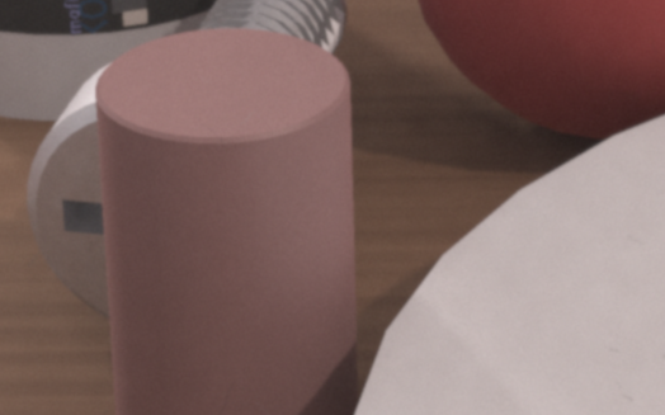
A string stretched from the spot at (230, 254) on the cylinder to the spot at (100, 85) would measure 2.8 cm.
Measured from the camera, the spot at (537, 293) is 49.9 cm away.
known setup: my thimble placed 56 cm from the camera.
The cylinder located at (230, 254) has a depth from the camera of 47.5 cm.
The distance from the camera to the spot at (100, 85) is 48.2 cm.
